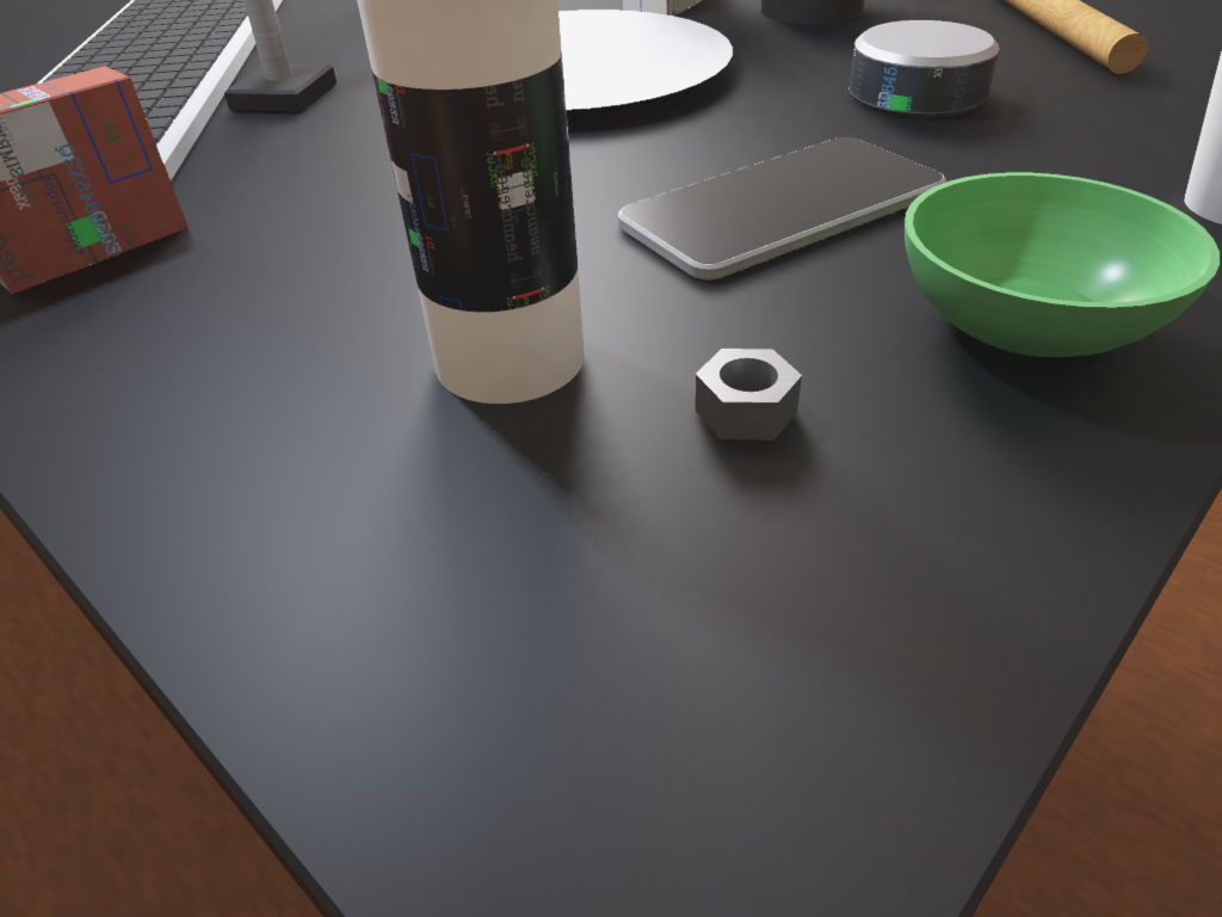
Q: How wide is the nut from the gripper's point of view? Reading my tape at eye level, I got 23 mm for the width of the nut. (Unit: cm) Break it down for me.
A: True span = 2.3 cm, as given
There's nothing to calculate: the width is 2.3 cm.
